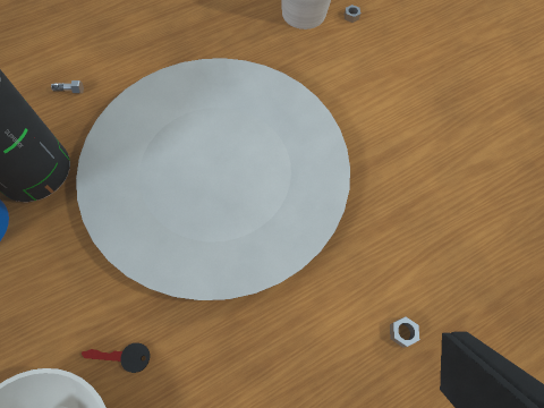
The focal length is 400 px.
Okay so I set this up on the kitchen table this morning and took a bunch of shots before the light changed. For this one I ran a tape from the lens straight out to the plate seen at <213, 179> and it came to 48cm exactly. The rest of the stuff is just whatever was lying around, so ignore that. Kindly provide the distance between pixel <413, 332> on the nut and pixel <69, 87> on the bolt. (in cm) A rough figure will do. 51
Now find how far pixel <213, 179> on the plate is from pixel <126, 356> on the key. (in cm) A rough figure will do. 21
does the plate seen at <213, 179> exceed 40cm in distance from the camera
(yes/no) yes
